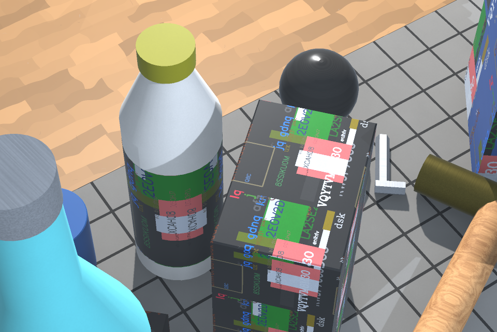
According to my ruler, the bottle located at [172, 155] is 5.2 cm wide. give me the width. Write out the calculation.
True size = 5.2 cm (given)
Answer: 5.2 cm
